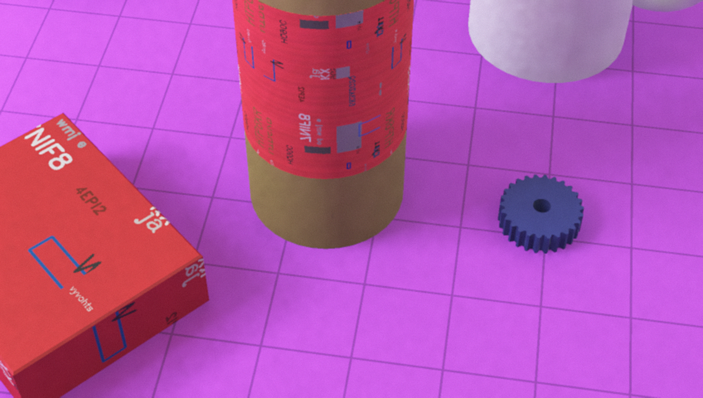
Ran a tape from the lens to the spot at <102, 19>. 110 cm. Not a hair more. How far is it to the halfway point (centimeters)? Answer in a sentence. That would be 55 cm.
